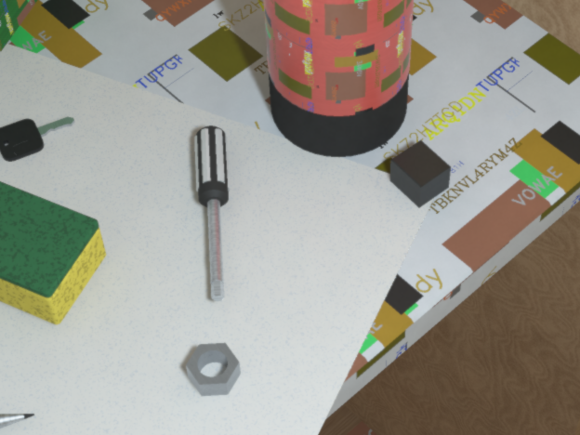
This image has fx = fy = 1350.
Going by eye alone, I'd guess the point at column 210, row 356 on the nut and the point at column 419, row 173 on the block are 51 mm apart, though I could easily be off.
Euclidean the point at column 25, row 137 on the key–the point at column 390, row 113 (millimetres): 231
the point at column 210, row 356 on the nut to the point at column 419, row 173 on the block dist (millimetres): 168
